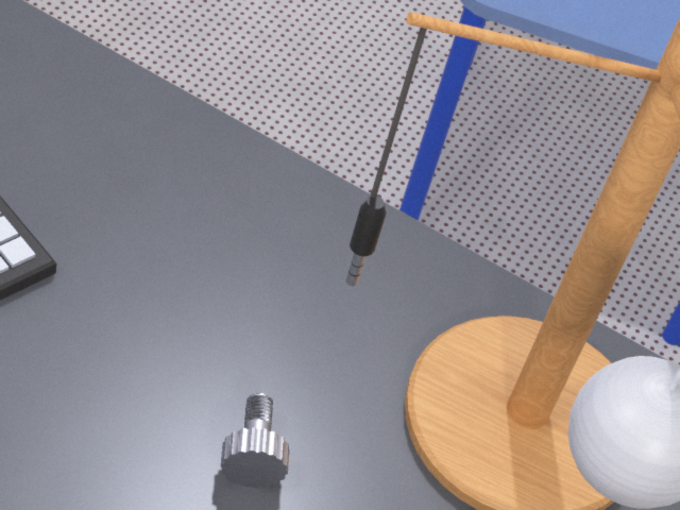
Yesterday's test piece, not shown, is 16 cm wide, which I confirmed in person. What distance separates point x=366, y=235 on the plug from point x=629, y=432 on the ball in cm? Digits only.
19.4
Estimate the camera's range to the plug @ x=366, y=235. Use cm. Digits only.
88.4
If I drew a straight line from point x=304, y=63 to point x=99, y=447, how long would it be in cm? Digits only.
157.2
